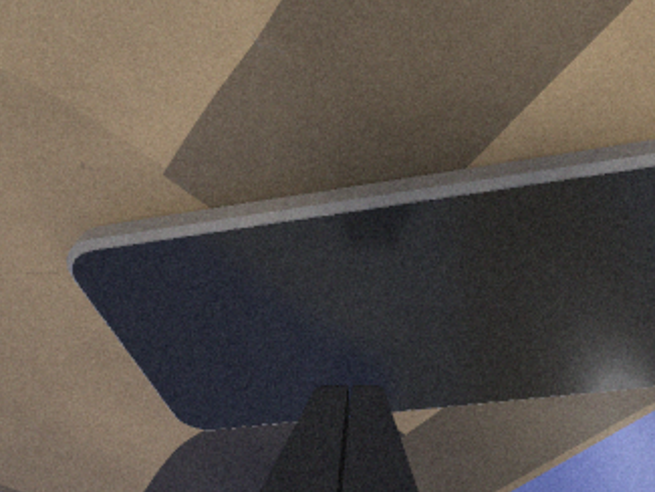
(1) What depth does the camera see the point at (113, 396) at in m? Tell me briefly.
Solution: Looks like 0.188m.
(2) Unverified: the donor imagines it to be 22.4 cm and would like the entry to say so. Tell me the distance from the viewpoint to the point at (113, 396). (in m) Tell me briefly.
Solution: 0.188m.
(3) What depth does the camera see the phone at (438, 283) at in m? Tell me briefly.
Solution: Somewhere near 0.132m.
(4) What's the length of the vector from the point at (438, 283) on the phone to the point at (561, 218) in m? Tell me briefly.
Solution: About 0.031m.
